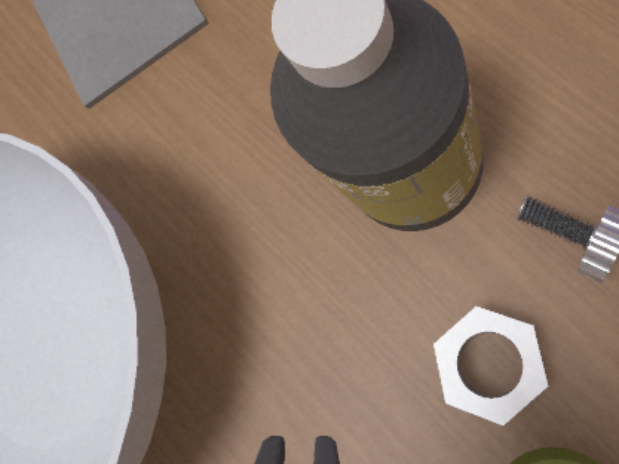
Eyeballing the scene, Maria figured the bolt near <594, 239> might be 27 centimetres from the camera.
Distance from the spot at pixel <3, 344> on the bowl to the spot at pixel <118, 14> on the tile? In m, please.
0.179m
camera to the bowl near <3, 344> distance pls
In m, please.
0.341m
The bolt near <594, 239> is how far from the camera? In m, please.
0.243m
